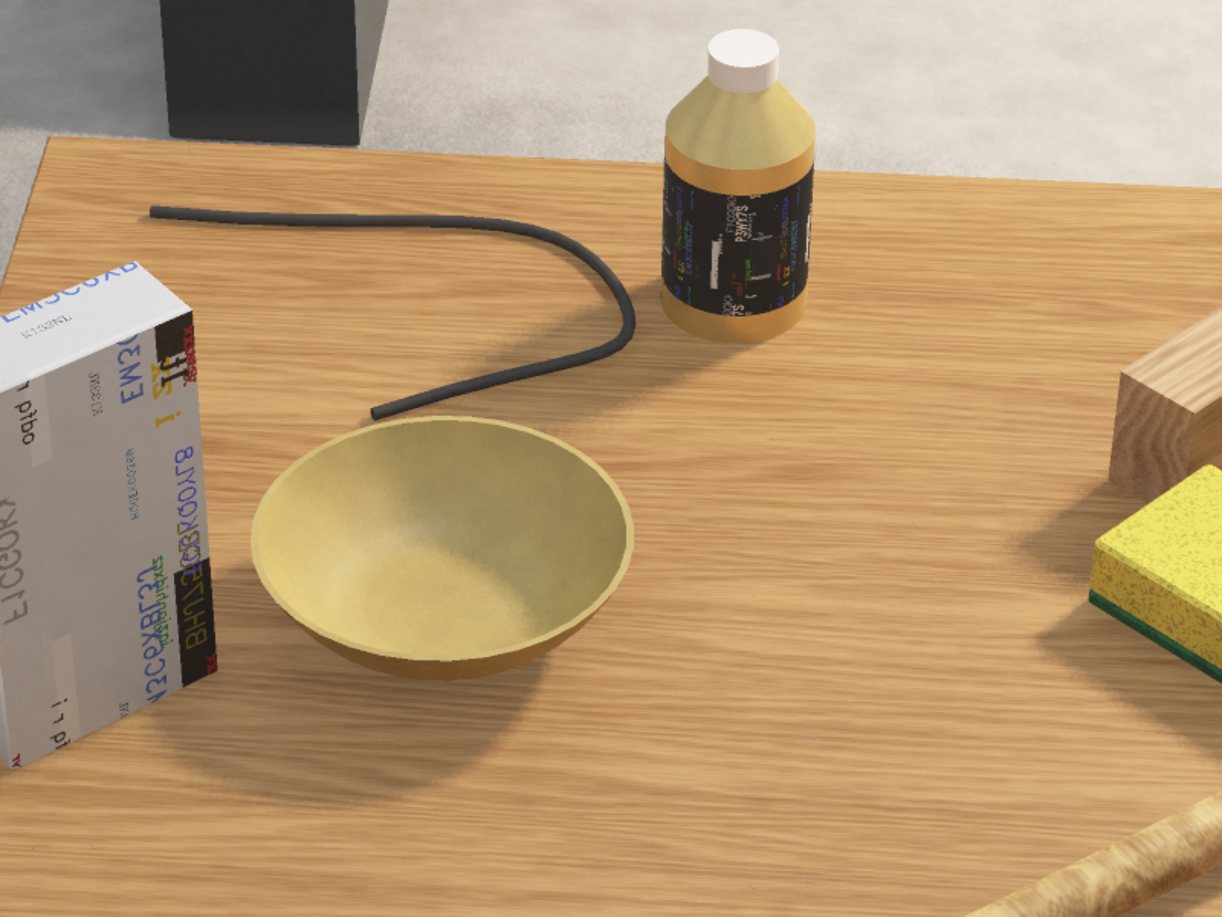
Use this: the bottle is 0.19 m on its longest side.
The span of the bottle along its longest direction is 0.19 m.
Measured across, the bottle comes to 0.09 m.
